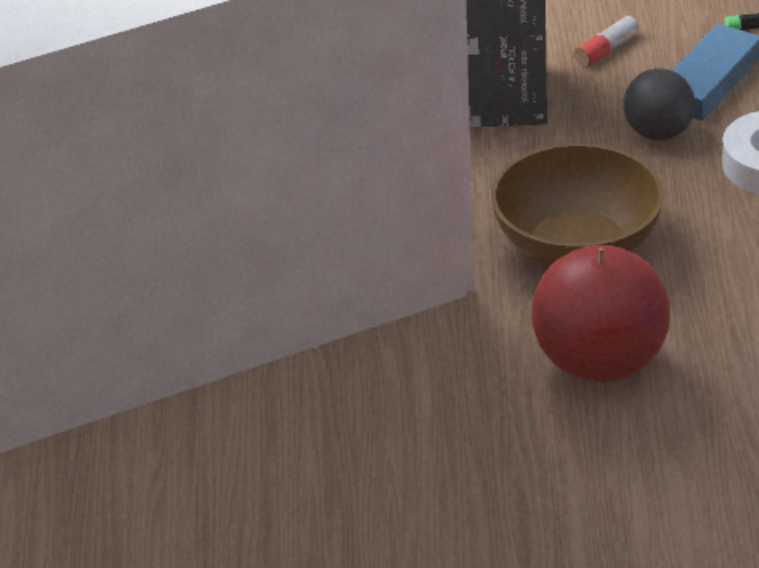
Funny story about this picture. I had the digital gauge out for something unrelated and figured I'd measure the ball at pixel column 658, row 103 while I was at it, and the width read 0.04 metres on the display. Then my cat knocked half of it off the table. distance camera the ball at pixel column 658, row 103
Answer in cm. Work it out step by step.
Real size ≈ 4.0 cm (from the question)
Edge pixels: (625, 104), (694, 104)
Size in the image = 694 - 625 = 69 px
Focal length ≈ 3450 px
Depth = focal length × real size / size in the image = 3450 × 4.0 / 69 = 200.0 cm
